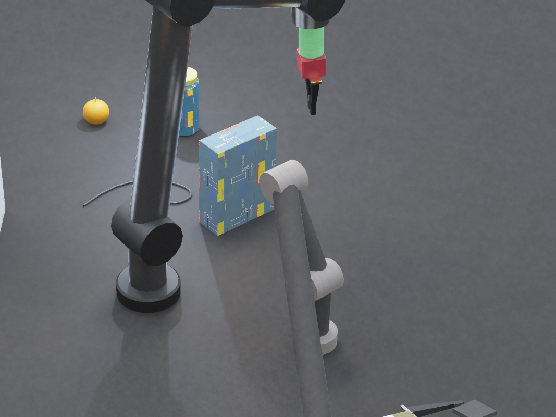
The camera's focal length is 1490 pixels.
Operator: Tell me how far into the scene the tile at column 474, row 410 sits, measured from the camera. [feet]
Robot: 8.3 ft
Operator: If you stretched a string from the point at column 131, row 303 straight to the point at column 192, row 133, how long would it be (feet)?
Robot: 2 ft
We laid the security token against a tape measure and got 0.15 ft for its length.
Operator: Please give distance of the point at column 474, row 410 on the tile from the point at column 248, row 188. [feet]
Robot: 2.5 ft
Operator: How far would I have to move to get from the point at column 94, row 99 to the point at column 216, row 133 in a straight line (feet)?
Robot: 1.6 ft
